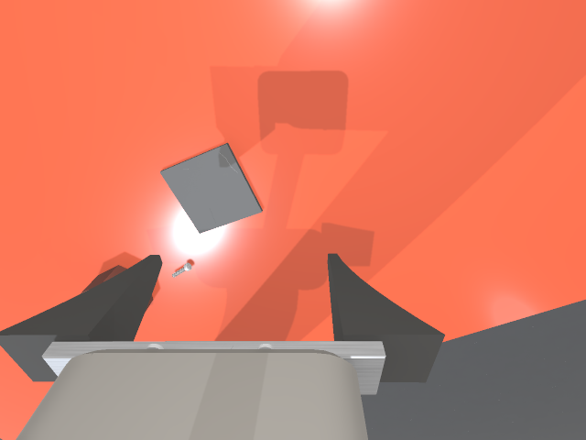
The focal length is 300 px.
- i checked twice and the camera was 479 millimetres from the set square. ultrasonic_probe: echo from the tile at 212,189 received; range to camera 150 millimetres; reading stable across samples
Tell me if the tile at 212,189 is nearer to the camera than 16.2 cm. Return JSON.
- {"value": true}
